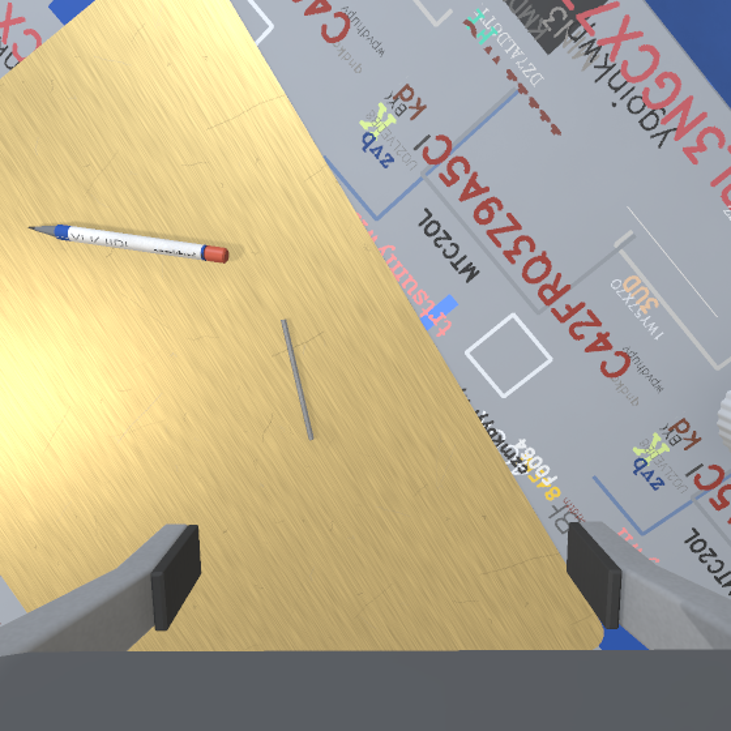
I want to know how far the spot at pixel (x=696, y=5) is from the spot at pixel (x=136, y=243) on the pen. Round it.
That's roughly 67 centimetres.
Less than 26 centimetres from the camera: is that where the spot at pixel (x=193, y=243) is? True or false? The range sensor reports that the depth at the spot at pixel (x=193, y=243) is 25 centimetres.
True.
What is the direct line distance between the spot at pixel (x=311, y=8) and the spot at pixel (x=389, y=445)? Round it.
Straight line: 21 centimetres.
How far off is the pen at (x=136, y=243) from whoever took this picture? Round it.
25 centimetres.
